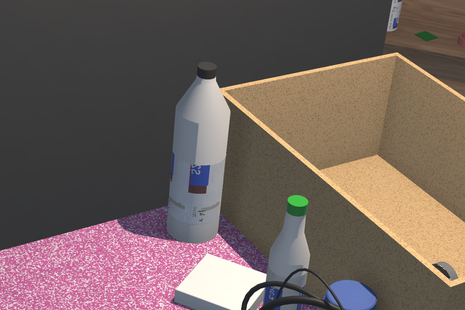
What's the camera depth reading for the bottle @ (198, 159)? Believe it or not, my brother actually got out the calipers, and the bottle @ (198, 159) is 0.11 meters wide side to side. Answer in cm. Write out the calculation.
Real size = 11.0 cm (as stated)
Endpoints: (172, 150), (225, 154)
Size in pixels = √((225 - 172)² + (154 - 150)²) = 53 px
Focal length ≈ 1110 px
Distance from the camera = focal length · real size / size in pixels = 1110 · 11.0 / 53 = 230.4 cm
